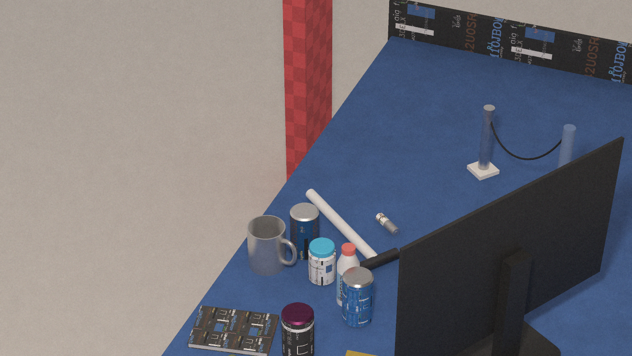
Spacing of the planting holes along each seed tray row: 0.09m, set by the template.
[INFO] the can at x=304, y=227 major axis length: 0.13m
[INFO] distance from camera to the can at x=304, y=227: 2.67m
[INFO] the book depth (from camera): 2.53m
